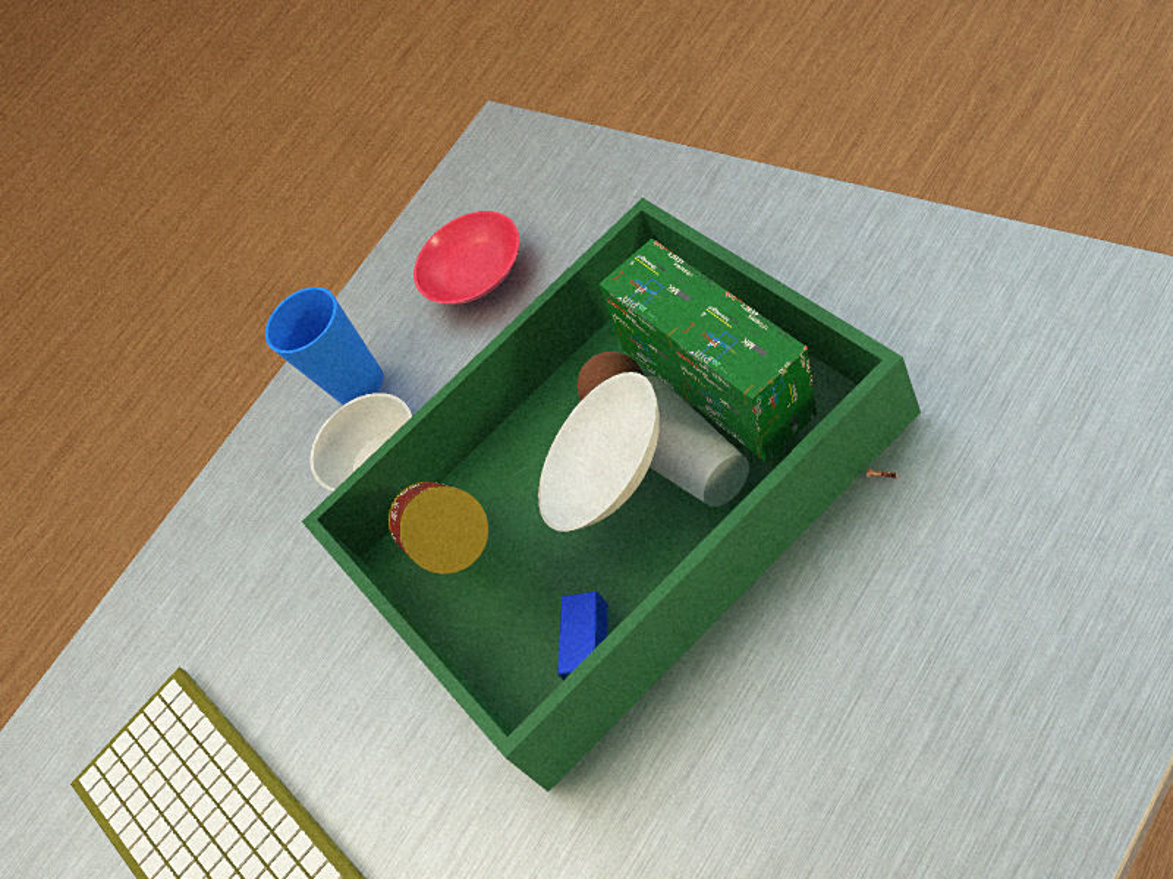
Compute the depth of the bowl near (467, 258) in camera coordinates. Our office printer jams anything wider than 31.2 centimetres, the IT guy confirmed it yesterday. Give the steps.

True span ≈ 11.0 cm
Edge pixels: (427, 297), (508, 217)
Span in pixels = √((508 - 427)² + (297 - 217)²) = 114 px
Focal length ≈ 1320 px
Distance = focal length · true span / span in pixels = 1320 · 11.0 / 114 = 127.4 cm
